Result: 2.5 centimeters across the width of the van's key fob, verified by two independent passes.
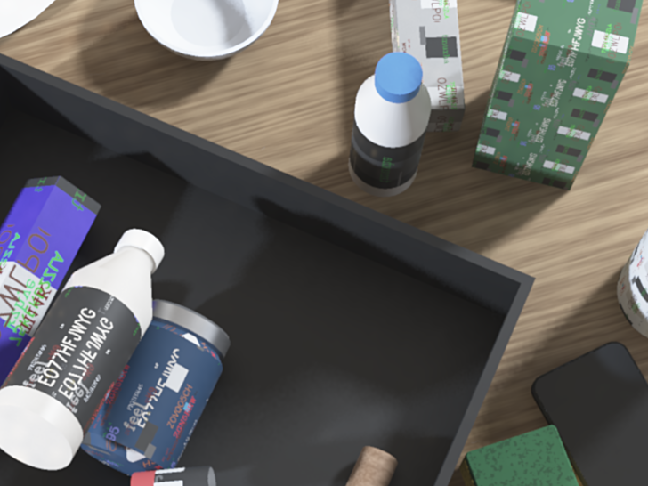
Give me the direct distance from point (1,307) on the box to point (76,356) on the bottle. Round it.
~11 centimeters

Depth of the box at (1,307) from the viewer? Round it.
~103 centimeters

